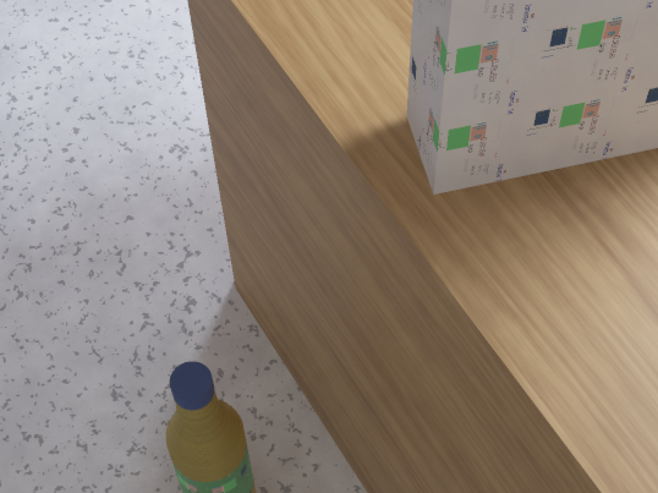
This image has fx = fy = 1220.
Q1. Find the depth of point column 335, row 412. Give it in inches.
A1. 40.1 inches

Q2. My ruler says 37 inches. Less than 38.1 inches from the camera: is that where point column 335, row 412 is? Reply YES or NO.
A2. YES

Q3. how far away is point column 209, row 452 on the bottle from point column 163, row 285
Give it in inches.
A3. 10.6 inches

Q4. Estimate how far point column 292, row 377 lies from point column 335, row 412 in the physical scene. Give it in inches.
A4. 3.8 inches

